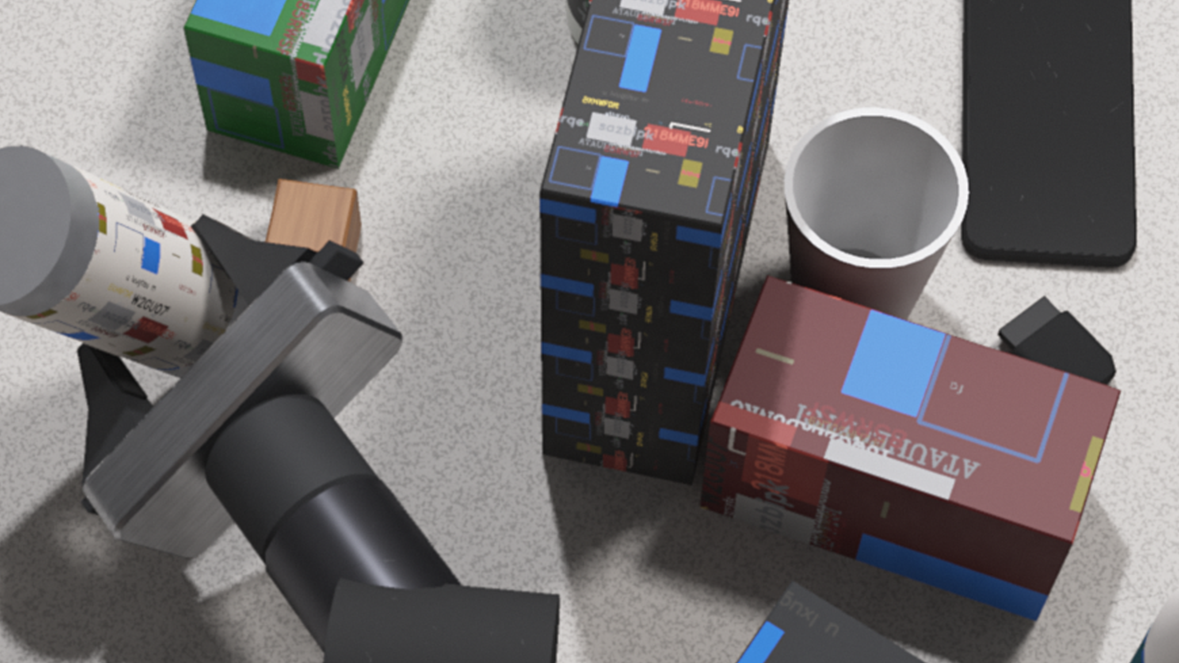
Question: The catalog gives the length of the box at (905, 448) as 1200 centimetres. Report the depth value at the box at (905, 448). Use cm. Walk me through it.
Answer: 1200 centimetres can't be right, so I'll go by the picture.
Real size ≈ 13.2 cm
Edges: (723, 387), (1083, 507)
Size in pixels = √((1083 - 723)² + (507 - 387)²) = 379 px
Focal length ≈ 2670 px
Depth = focal length × real size / size in pixels = 2670 × 13.2 / 379 = 93.0 cm
